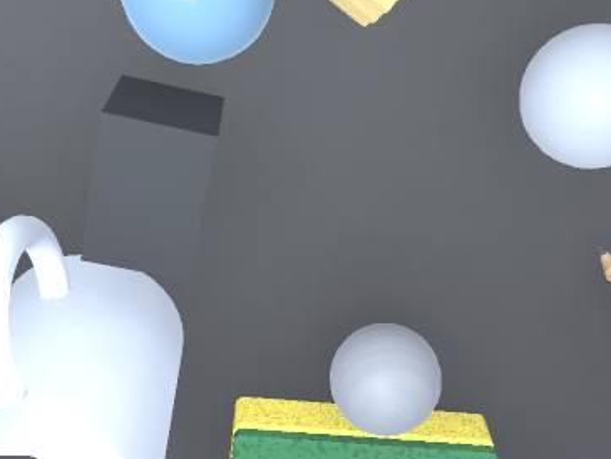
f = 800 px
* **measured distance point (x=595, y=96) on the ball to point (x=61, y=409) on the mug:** 17 centimeters
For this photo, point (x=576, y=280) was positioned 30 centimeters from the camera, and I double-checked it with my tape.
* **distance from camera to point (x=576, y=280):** 30 centimeters
